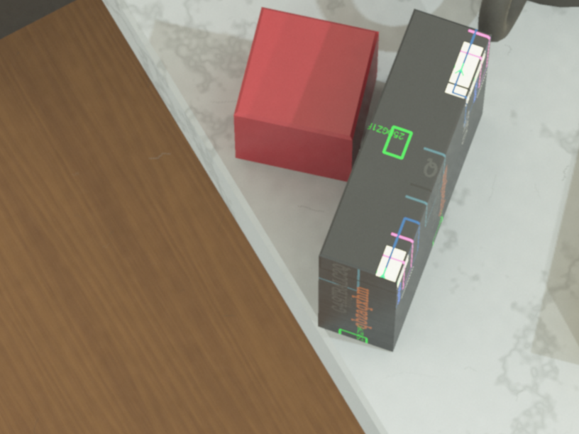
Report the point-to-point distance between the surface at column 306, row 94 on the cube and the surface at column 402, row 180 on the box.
6 centimetres.
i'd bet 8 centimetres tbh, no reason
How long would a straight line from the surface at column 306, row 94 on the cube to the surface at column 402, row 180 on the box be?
6 centimetres.
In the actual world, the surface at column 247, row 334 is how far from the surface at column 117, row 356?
7 centimetres.
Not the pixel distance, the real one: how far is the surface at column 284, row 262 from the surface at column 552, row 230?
10 centimetres.
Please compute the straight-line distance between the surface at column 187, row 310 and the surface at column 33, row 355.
8 centimetres.
